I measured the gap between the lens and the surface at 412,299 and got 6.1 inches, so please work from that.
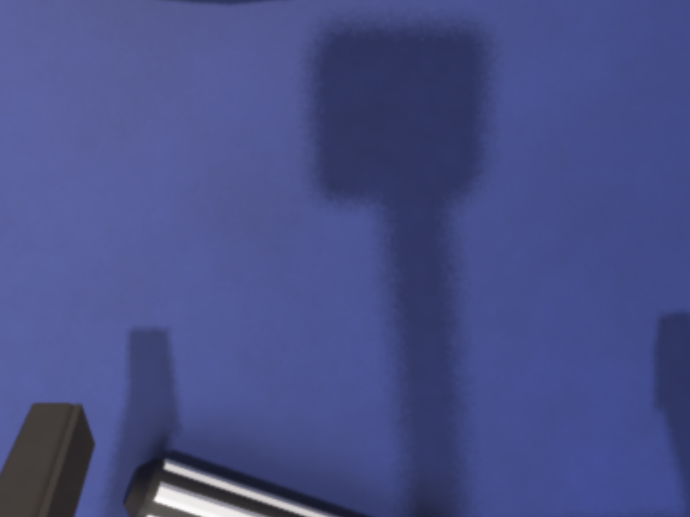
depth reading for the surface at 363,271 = 6 inches
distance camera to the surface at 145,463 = 6 inches
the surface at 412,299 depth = 6.1 inches
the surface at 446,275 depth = 6.1 inches
